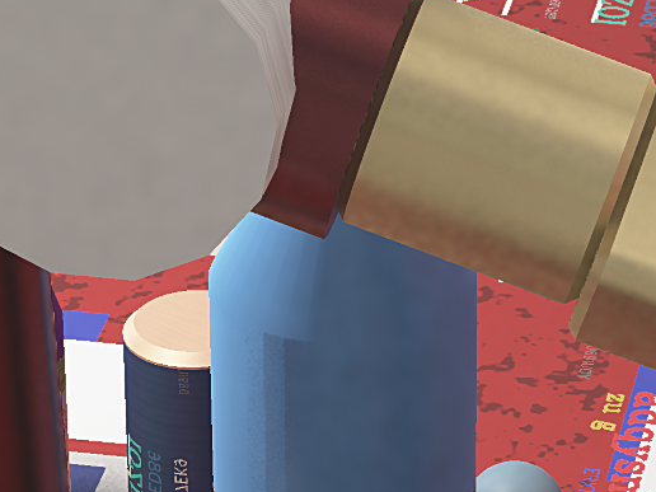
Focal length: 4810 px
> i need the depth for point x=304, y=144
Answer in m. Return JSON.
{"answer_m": 1.3}
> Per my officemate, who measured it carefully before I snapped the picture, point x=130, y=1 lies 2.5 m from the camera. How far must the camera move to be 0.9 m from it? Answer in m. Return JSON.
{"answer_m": 1.6}
